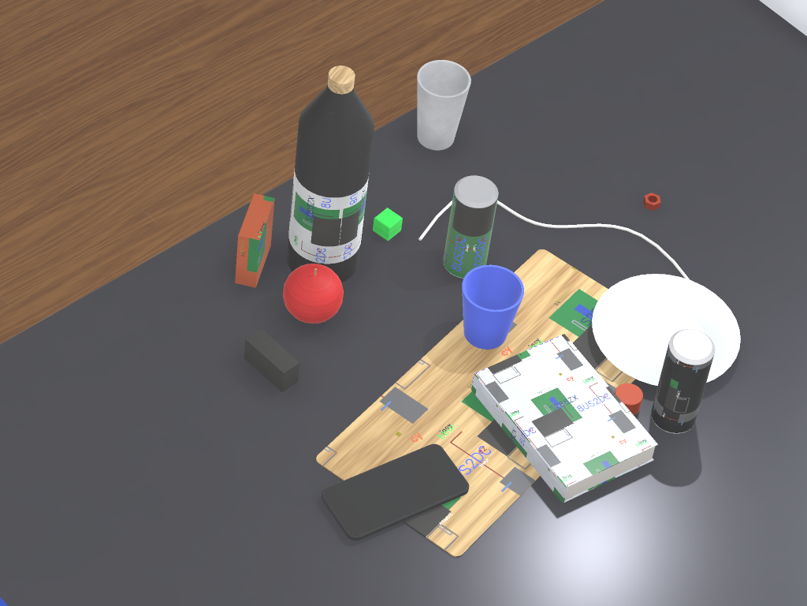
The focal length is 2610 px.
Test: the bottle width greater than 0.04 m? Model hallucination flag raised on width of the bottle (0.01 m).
Yes

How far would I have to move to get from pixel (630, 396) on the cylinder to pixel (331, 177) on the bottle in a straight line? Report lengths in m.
0.43

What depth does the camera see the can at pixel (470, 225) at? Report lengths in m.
3.12

